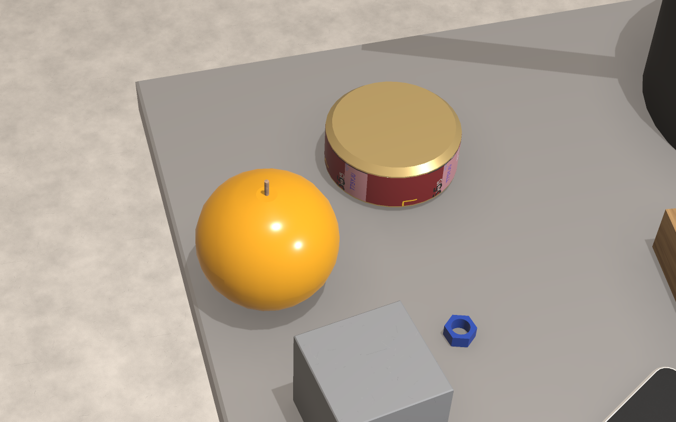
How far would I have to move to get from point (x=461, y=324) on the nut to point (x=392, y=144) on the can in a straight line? Around 4.8 inches.
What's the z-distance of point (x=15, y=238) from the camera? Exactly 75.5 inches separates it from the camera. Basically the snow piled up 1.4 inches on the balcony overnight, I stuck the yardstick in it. The camera is 75.5 inches from point (x=15, y=238).
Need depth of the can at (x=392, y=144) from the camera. 28.3 inches.
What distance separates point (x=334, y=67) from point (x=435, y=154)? It comes to 5.4 inches.
